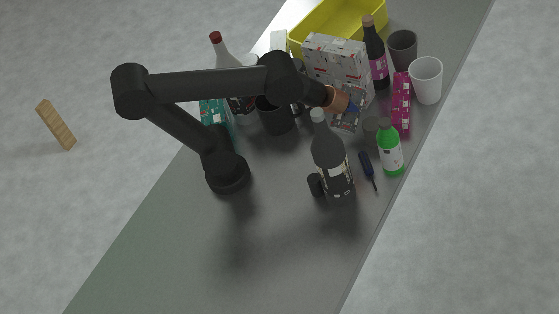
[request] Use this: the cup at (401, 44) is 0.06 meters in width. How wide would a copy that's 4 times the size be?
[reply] 0.24 meters
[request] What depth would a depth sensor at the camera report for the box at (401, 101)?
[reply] 1.5 meters
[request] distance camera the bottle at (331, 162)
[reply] 1.3 meters
